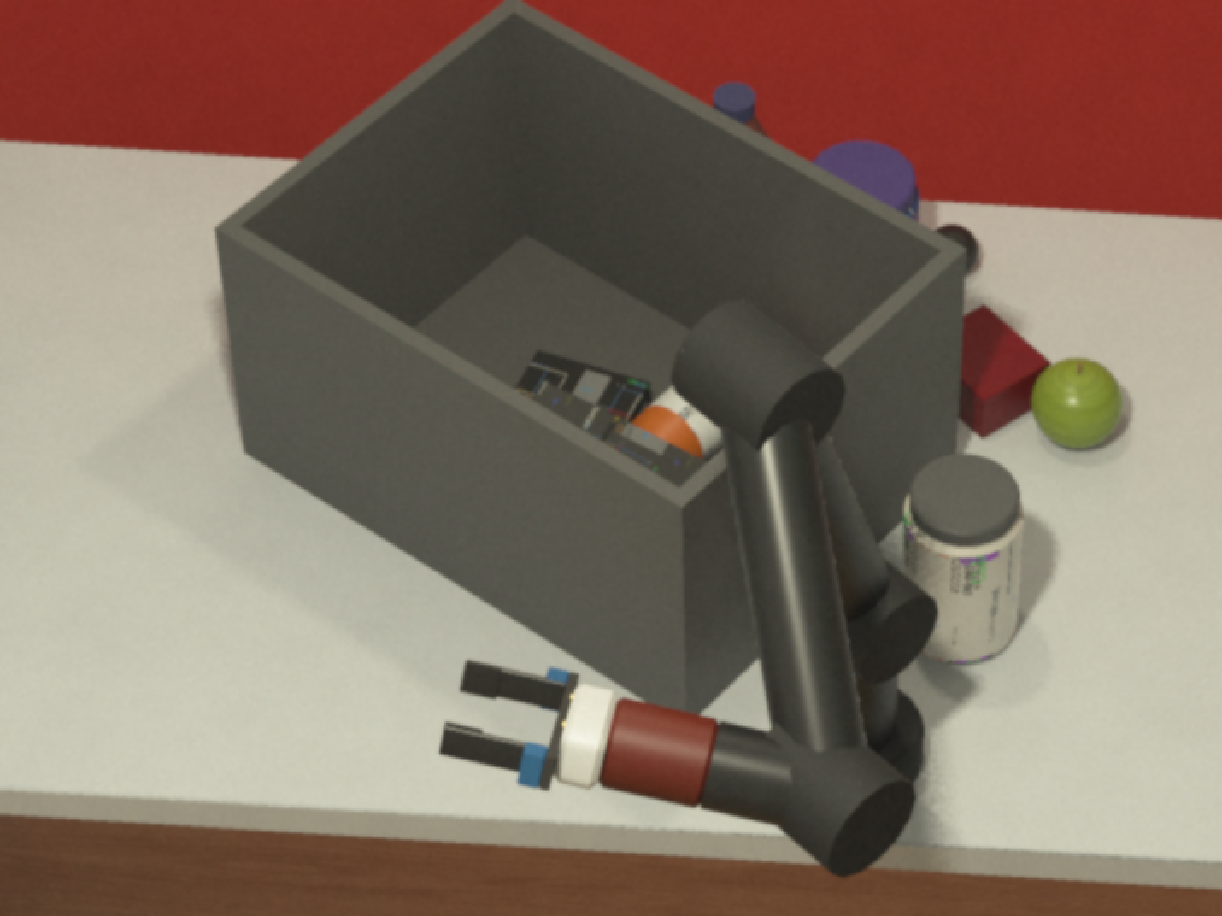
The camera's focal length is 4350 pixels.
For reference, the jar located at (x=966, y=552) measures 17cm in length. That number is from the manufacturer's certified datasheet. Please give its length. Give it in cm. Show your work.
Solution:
Real size ≈ 17.0 cm (as stated)
So the length is 17.0 cm.
